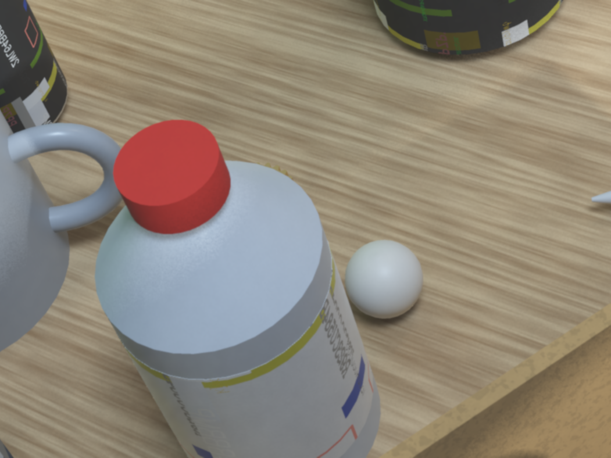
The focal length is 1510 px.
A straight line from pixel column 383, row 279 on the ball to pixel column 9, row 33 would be 182 millimetres long.
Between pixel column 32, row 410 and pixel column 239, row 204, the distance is 165 millimetres.
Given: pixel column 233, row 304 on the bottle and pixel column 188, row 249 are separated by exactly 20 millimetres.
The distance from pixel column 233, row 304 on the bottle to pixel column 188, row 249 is 20 millimetres.
